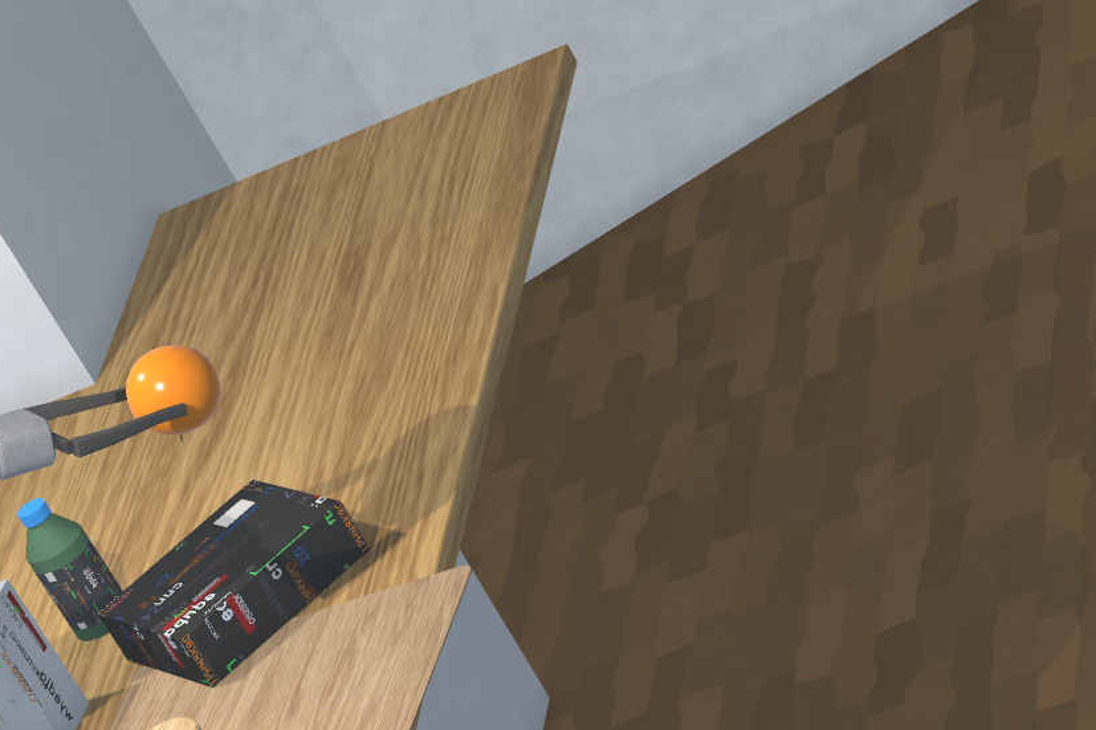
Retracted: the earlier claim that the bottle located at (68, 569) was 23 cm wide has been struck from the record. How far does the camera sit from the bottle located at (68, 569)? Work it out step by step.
Actual size ≈ 6.2 cm
Opposite edges: (42, 584), (95, 549)
Size in pixels = √((95 - 42)² + (584 - 549)²) = 64 px
Focal length ≈ 4720 px
Distance = focal length × actual size / size in pixels = 4720 × 6.2 / 64 = 457.2 cm
